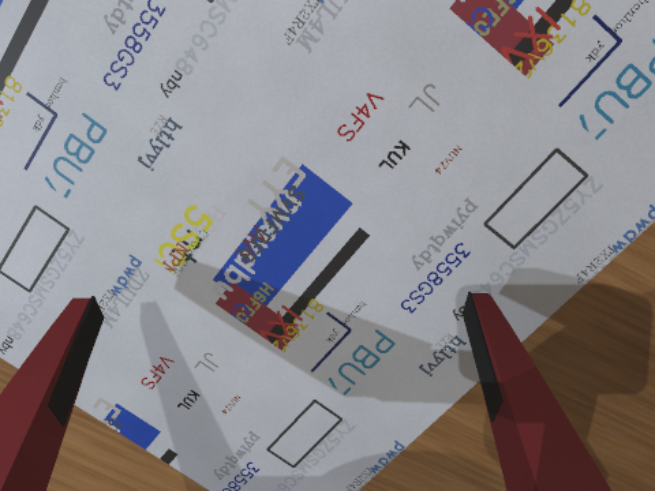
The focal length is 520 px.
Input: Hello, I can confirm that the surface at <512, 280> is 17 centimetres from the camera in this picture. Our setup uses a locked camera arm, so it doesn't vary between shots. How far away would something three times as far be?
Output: 51 centimetres
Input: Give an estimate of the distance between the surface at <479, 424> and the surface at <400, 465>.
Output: 3.4 centimetres
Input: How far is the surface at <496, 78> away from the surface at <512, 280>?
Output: 6.4 centimetres
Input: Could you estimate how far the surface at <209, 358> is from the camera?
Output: 18.7 centimetres
